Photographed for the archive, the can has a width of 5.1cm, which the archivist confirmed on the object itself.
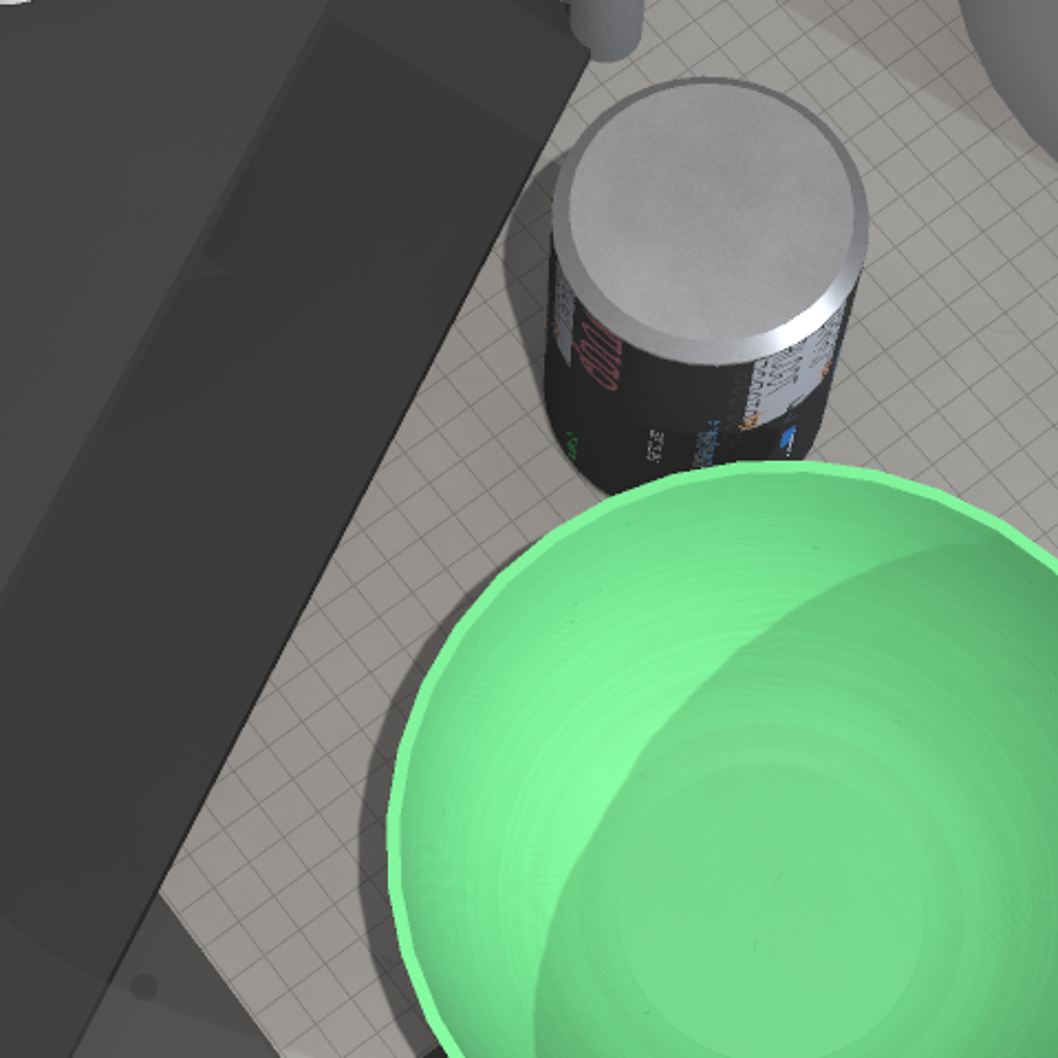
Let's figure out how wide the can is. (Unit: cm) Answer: 5.1cm.
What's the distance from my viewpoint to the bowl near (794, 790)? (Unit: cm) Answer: About 58.8cm.
